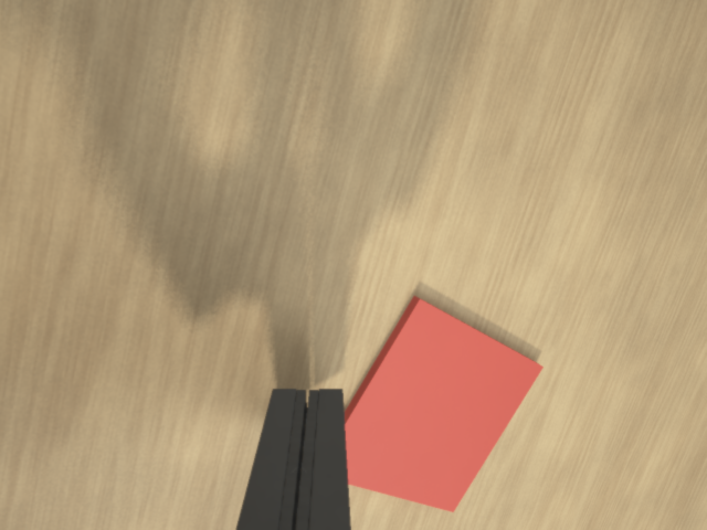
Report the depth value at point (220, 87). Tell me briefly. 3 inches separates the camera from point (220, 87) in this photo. 3 inches from the camera.
